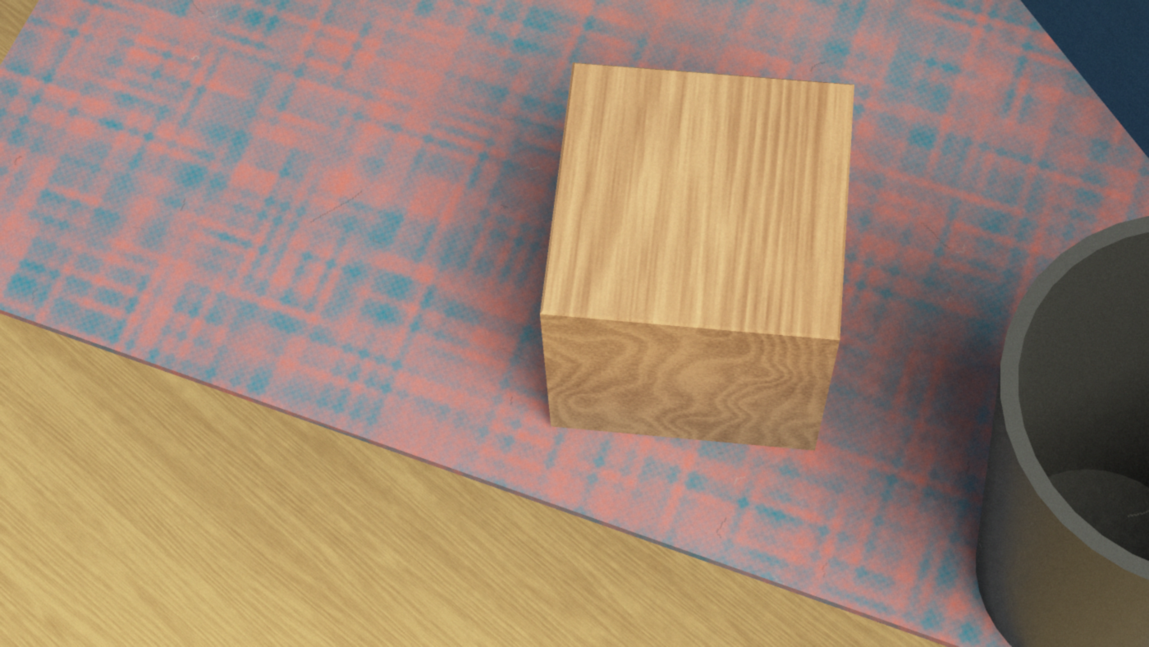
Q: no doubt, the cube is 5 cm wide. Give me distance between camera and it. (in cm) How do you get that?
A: Actual size = 5.0 cm (from the question)
Endpoints: (549, 243), (842, 268)
Size in the image = √((842 - 549)² + (268 - 243)²) = 294 px
Focal length ≈ 1960 px
Distance from the camera = focal length × actual size / size in the image = 1960 × 5.0 / 294 = 33.3 cm
